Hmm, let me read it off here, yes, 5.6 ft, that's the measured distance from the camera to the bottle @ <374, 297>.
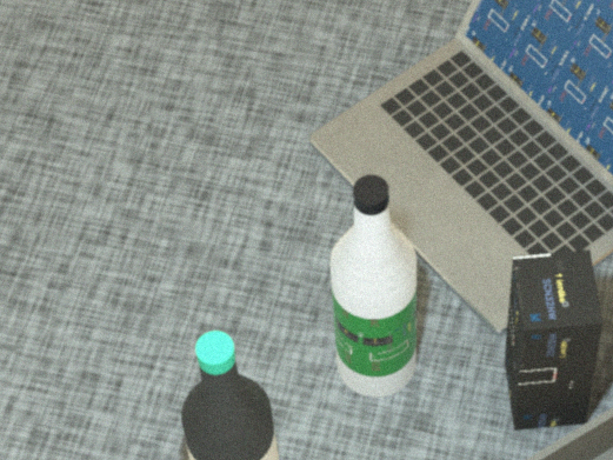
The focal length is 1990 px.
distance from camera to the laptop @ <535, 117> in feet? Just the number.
6.6

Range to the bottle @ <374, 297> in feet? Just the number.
5.6

